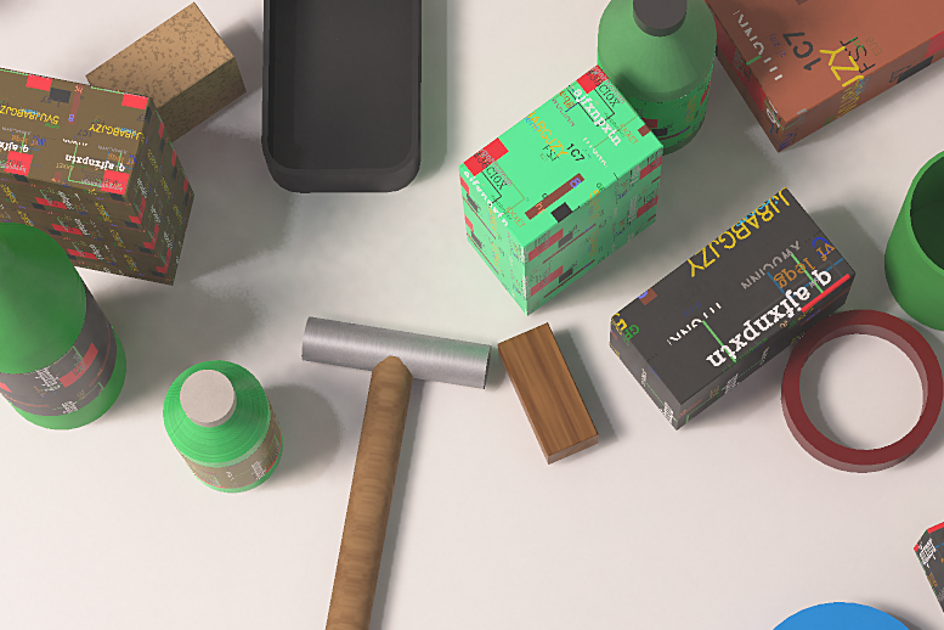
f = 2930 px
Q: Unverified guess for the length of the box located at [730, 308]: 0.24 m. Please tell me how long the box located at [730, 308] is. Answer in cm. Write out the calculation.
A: Distance from the camera ≈ 171.0 cm
Edge pixels: (637, 378), (825, 237)
Size in pixels = √((825 - 637)² + (378 - 237)²) = 235 px
True size = distance from the camera · size in pixels / focal length = 171.0 · 235 / 2930 = 13.7 cm
